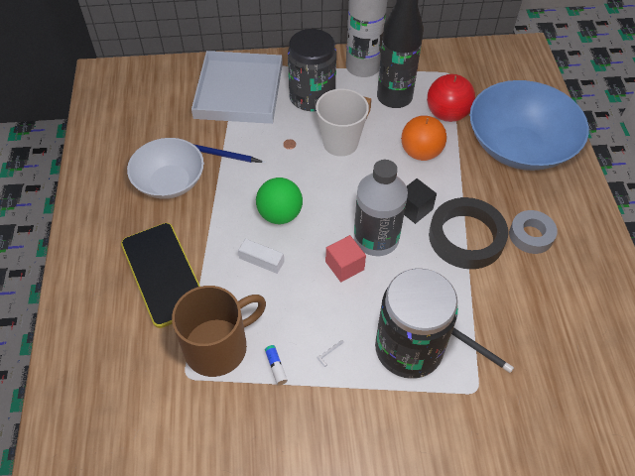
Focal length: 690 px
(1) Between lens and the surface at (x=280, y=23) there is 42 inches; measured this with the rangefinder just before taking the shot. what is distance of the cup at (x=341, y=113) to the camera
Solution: It's 33.3 inches away.
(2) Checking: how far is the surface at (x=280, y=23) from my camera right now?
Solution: 42 inches, as you mentioned.
